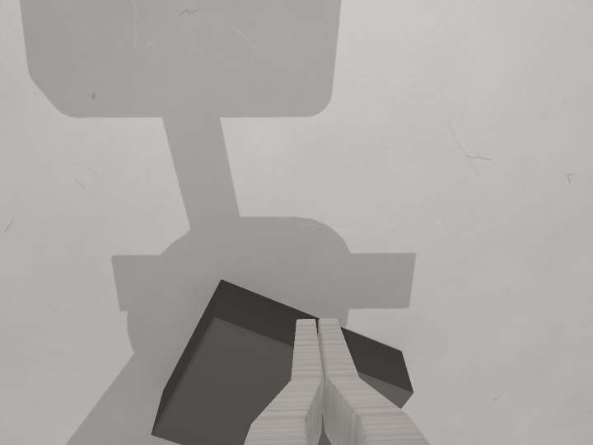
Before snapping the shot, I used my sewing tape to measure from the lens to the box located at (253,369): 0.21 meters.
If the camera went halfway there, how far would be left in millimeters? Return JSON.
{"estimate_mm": 105}

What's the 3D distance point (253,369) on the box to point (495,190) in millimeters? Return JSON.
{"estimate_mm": 117}

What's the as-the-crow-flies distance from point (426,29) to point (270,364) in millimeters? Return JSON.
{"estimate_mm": 135}

